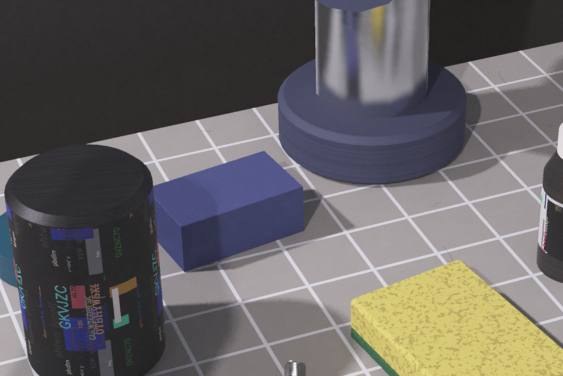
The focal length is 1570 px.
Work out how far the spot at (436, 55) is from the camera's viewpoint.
121.8 cm
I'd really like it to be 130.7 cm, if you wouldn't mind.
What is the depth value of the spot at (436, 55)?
121.8 cm
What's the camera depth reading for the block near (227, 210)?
89.5 cm
